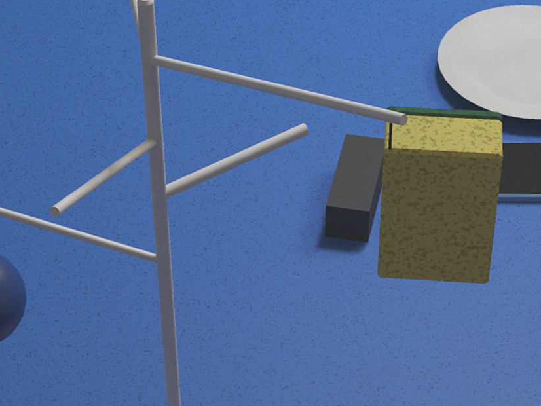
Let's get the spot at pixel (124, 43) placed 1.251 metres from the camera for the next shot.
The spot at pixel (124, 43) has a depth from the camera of 1.709 metres.
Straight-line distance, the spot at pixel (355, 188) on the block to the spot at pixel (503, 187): 0.139 metres.
